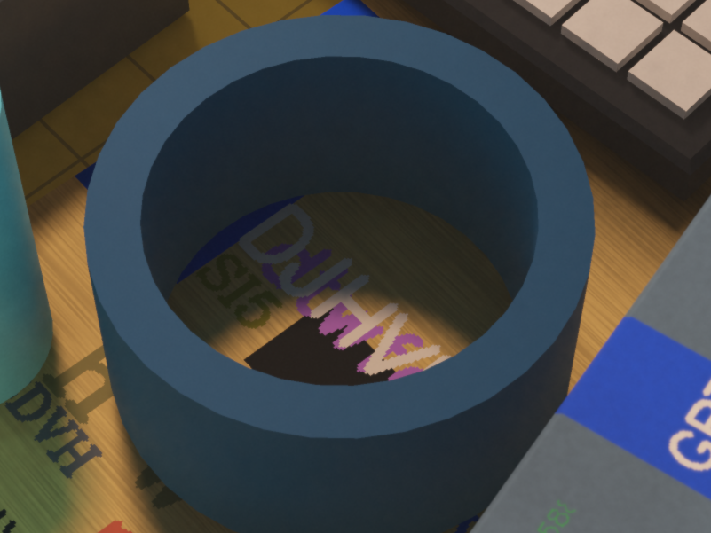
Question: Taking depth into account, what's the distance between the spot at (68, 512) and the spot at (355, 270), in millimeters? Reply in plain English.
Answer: About 81 millimetres apart.

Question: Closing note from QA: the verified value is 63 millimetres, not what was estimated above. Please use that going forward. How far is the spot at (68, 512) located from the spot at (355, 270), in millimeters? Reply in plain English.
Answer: It comes to 63 millimetres.

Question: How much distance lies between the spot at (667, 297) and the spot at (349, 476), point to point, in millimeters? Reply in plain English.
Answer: 141 millimetres

